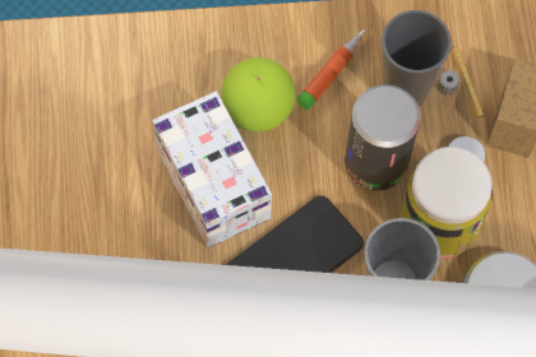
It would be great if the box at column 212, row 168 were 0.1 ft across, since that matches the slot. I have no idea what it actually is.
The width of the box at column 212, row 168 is 0.3 ft.
